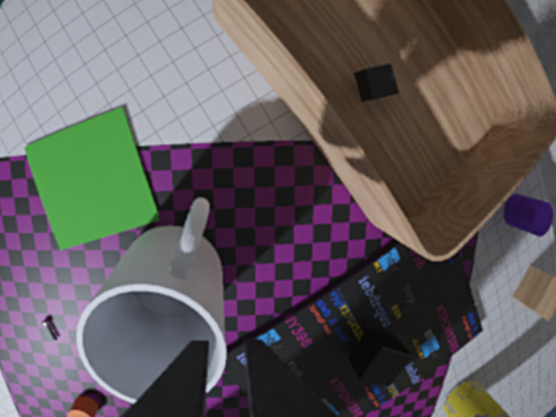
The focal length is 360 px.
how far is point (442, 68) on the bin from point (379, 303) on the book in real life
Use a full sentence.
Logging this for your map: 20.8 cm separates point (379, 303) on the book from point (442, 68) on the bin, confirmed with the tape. The Euclidean distance from point (379, 303) on the book to point (442, 68) on the bin measures 20.8 cm.
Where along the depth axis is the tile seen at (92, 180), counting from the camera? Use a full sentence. The z-distance from the camera to the tile seen at (92, 180) is 24.3 cm.
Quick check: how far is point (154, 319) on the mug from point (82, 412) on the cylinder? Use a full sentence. The direct distance between point (154, 319) on the mug and point (82, 412) on the cylinder works out to 13.4 cm.
